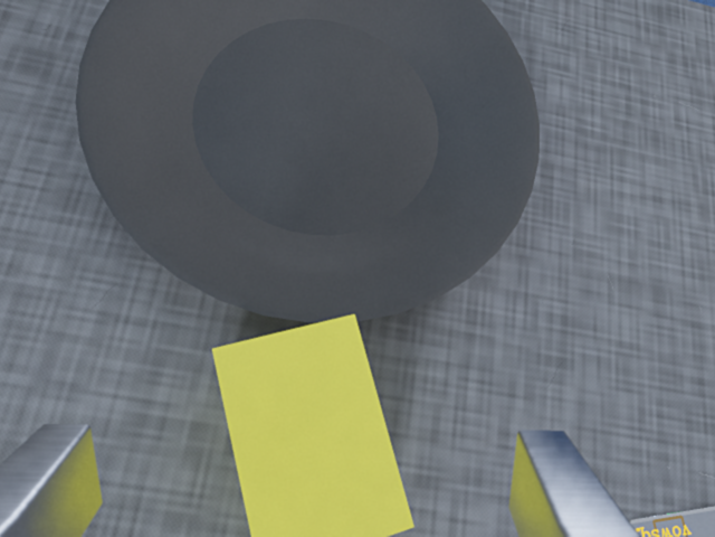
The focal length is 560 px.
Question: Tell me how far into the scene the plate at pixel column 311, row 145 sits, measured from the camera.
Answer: Around 27.8 cm

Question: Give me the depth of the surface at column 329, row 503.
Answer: Around 17.8 cm

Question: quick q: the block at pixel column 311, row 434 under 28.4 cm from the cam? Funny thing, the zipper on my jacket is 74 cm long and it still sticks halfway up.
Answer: Yes

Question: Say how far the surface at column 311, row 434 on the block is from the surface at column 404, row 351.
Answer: Around 8.5 cm

